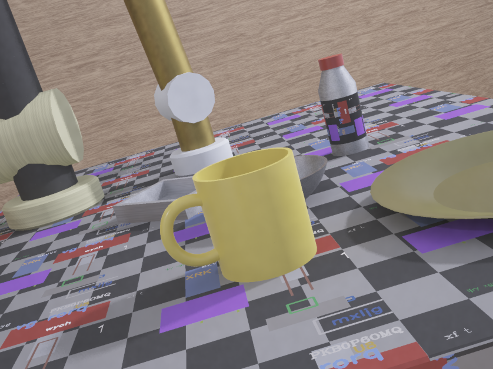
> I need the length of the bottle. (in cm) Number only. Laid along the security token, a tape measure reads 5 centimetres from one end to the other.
12.1
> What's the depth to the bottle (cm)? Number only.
70.8
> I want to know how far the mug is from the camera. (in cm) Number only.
41.5
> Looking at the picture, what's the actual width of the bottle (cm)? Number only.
4.6
